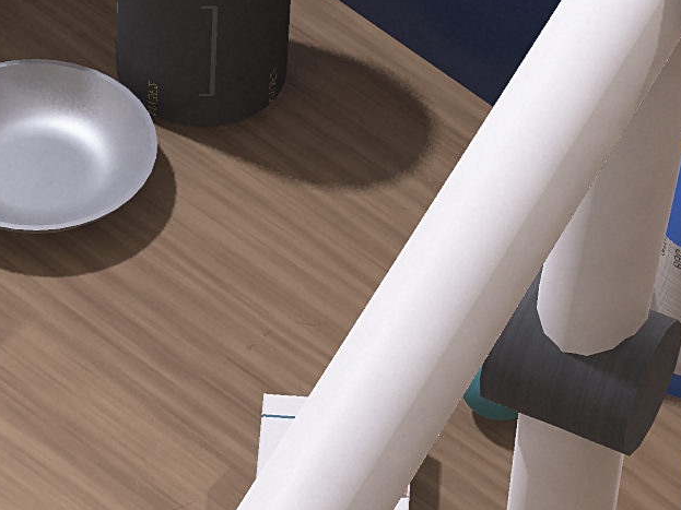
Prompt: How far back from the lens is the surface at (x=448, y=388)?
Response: 1.46 meters.

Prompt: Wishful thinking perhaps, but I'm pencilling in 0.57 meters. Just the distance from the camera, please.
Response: 1.46 meters.

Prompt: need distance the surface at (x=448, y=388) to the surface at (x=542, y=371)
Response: 0.25 meters.

